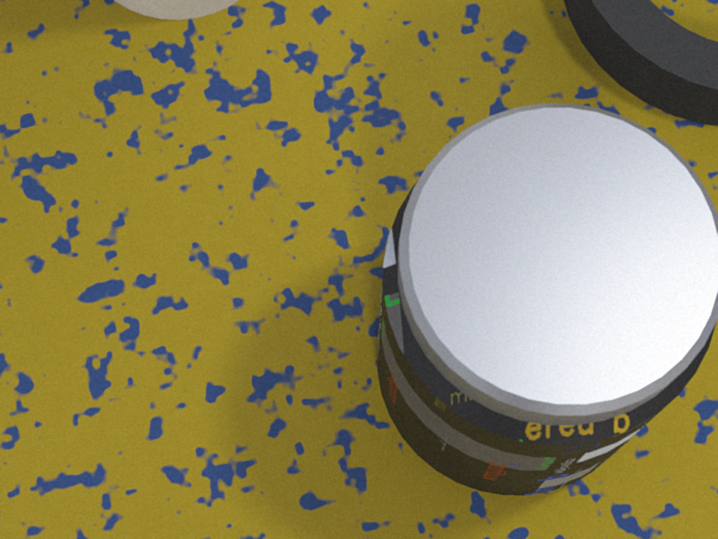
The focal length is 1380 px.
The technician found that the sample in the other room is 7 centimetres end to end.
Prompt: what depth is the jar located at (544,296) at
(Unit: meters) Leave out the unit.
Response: 0.289

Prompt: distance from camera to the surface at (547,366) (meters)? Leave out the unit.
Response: 0.285

